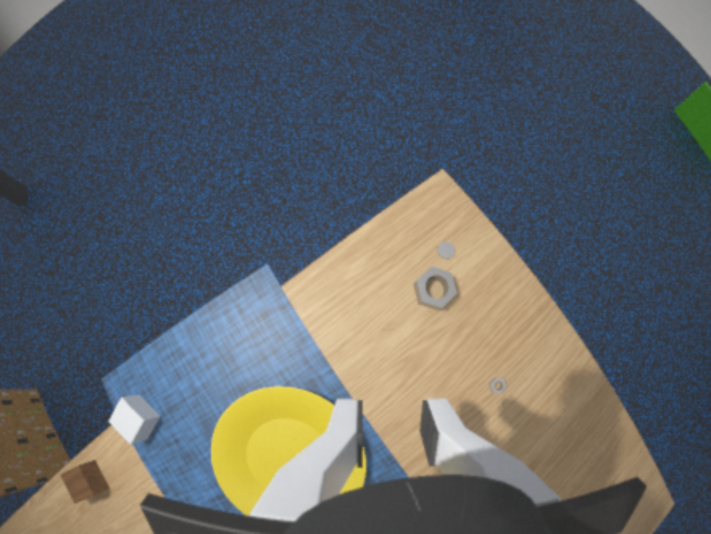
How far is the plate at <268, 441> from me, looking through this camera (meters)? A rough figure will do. 0.31 metres
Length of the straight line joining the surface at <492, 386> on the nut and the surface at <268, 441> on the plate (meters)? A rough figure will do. 0.24 metres
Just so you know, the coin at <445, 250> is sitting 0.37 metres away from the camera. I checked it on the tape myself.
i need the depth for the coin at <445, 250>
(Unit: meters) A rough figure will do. 0.37 metres
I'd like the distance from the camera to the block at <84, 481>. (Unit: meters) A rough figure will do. 0.26 metres
